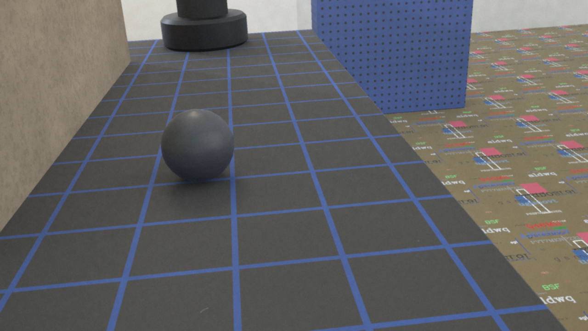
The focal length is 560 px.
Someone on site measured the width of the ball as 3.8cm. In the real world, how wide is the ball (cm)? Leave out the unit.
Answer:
3.8
